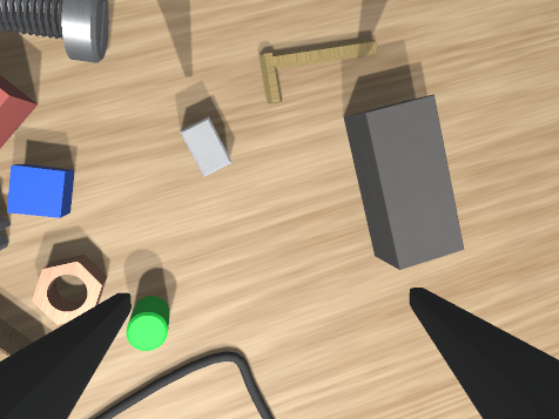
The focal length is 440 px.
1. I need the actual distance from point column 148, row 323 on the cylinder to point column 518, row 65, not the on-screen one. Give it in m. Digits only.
0.283
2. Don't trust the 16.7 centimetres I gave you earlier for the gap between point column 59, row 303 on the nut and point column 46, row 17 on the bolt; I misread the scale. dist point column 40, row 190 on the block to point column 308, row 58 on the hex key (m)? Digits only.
0.165
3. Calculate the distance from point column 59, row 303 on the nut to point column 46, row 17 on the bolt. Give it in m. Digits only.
0.152
